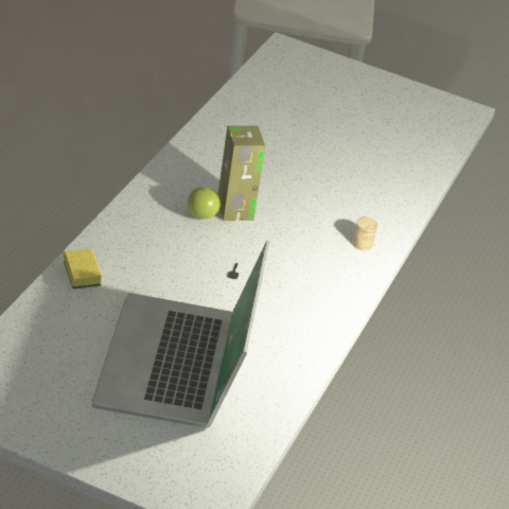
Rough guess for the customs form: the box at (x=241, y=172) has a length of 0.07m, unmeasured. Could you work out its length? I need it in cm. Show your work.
Depth: about 315.4 cm
Opposite edges: (234, 220), (247, 125)
Apparent size = sqrt((247 - 234)^2 + (220 - 125)^2) = 96 px
Focal length: about 1430 px
True size = depth * apparent size / focal length = 315.4 * 96 / 1430 = 21.2 cm
